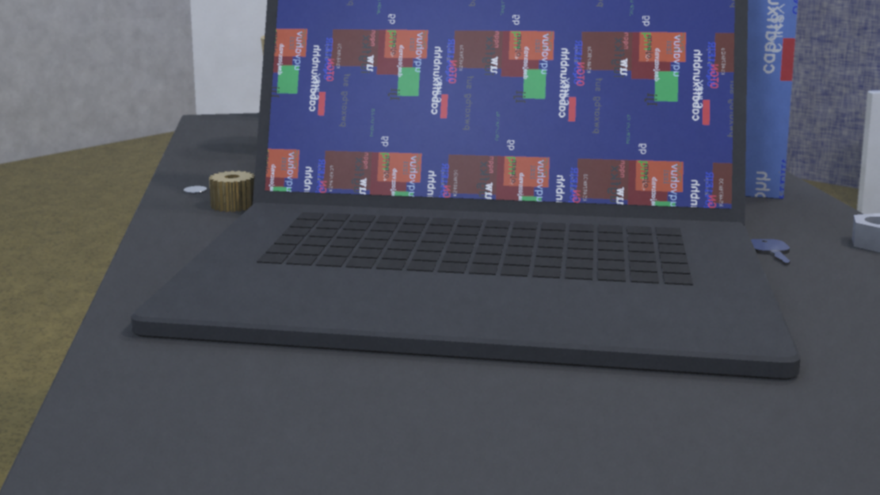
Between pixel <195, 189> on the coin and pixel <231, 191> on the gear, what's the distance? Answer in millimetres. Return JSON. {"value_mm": 72}
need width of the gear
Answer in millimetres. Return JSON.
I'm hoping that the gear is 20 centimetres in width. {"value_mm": 33}
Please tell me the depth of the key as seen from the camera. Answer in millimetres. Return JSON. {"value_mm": 733}
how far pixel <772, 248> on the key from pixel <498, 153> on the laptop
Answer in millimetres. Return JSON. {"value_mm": 196}
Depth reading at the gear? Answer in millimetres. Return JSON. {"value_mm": 843}
